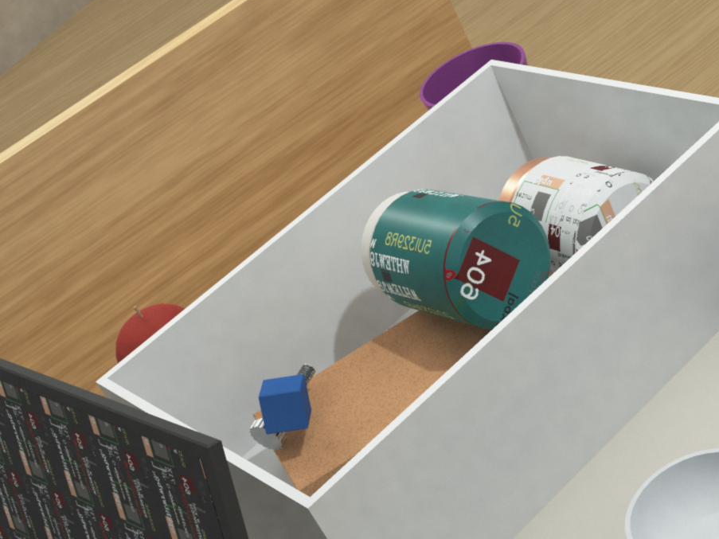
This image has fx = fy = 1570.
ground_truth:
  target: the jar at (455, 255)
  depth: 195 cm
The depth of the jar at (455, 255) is 195 cm.
